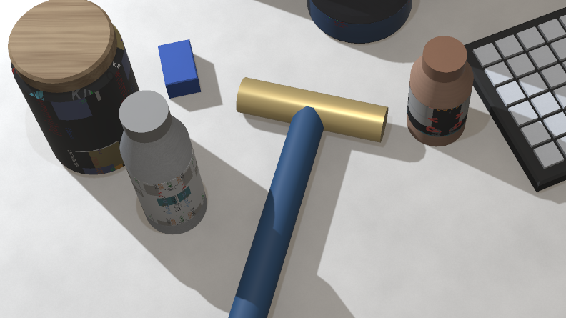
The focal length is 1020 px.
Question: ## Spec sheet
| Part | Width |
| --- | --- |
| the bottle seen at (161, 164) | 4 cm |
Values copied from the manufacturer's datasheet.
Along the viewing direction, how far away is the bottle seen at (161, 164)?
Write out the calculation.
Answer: Actual size = 4.0 cm (given)
Opposite edges: (128, 173), (193, 151)
Apparent size = sqrt((193 - 128)^2 + (173 - 151)^2) = 69 px
Distance = focal length * actual size / apparent size = 1020 * 4.0 / 69 = 59.1 cm
